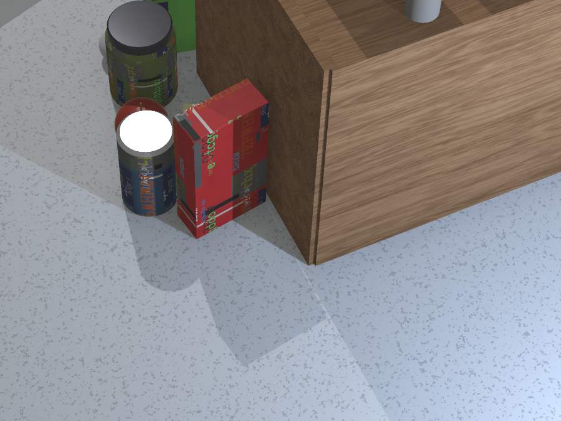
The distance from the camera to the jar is 1.74m.
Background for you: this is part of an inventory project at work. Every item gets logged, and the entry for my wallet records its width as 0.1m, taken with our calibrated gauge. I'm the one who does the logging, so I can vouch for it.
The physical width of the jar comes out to 0.08m.
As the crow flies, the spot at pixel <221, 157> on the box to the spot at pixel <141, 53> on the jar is 0.19m.
